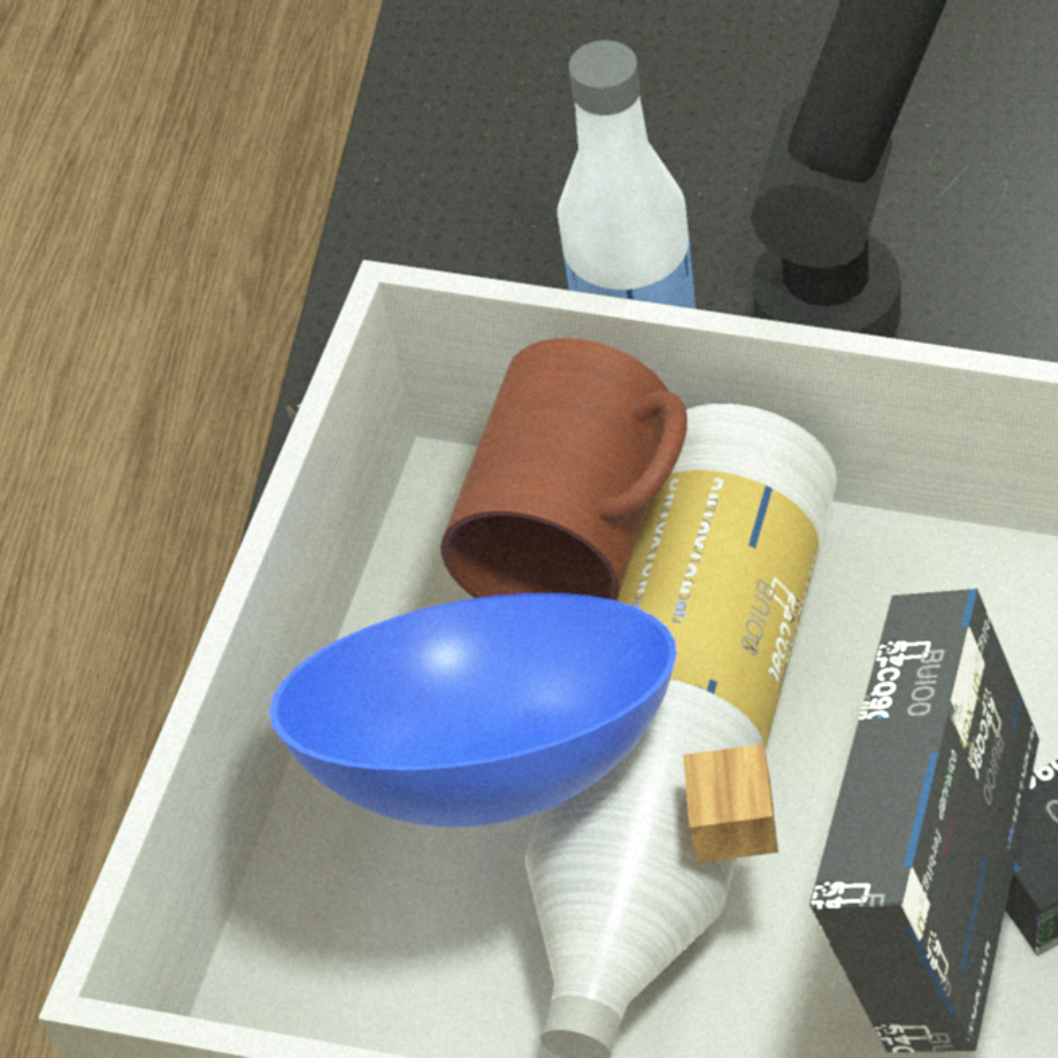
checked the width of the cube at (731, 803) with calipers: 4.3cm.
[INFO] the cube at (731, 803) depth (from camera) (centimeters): 137.2
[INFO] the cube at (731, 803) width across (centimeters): 4.3
